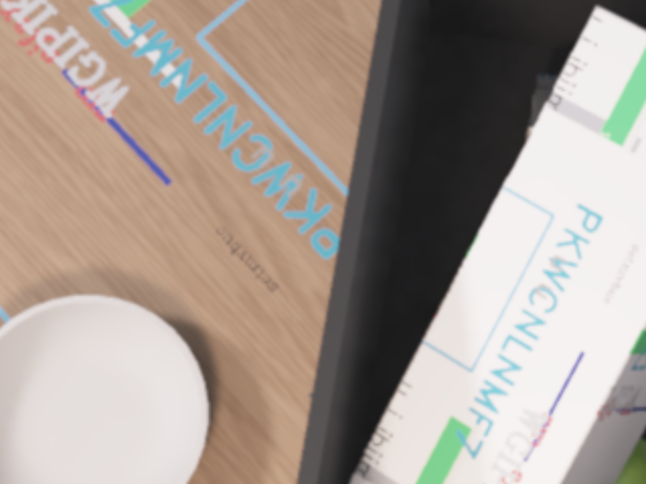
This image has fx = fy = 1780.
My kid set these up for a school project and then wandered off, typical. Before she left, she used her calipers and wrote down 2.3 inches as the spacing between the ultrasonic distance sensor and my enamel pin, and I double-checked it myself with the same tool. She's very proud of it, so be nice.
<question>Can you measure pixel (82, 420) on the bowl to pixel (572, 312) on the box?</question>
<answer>10.1 inches</answer>
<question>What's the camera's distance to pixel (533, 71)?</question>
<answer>32.4 inches</answer>
